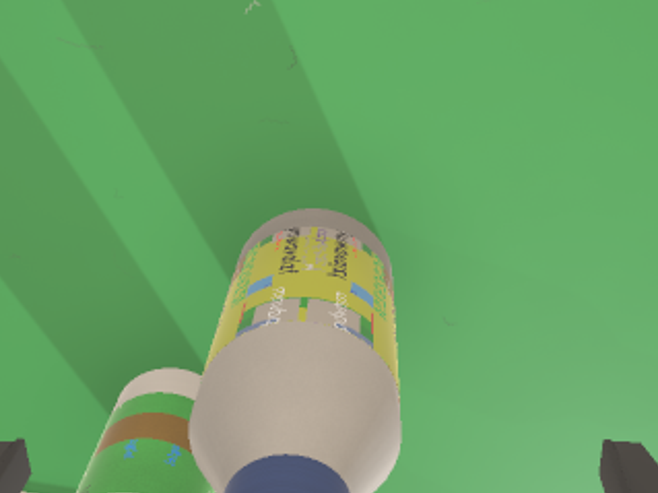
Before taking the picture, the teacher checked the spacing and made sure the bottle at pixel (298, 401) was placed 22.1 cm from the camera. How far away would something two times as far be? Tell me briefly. That comes to 44.2 cm.
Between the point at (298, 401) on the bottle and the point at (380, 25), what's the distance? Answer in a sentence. In the real scene, the point at (298, 401) on the bottle and the point at (380, 25) are separated by 13.2 cm, point to point.
